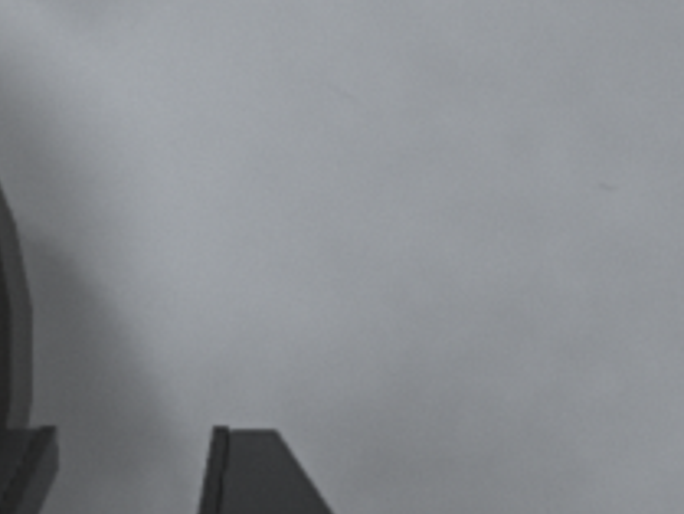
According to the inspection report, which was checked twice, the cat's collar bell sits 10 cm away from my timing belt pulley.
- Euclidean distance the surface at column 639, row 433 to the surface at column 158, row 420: 9 cm
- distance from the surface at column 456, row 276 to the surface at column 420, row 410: 3 cm
